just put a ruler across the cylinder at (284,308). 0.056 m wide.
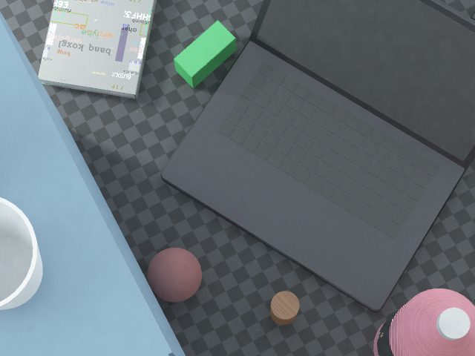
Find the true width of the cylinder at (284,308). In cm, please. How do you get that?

Real span ≈ 5.6 cm (from the question)
No estimate is needed, so the answer is 5.6 cm.
